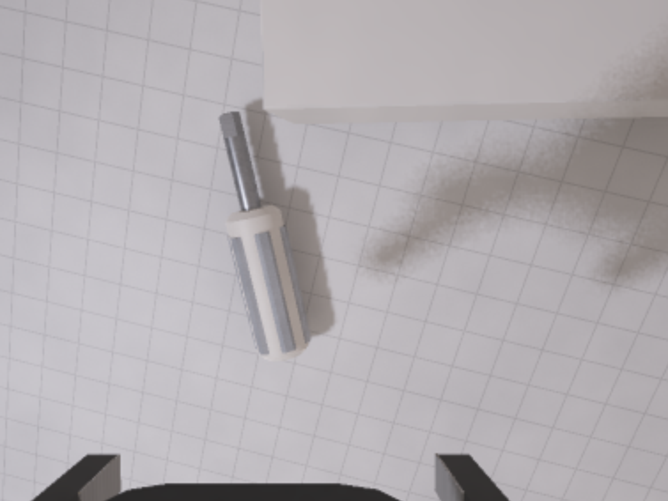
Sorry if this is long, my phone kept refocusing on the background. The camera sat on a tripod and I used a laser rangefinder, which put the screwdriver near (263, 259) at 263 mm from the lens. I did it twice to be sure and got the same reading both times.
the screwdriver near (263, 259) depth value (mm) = 263
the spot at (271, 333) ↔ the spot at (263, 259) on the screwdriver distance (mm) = 41
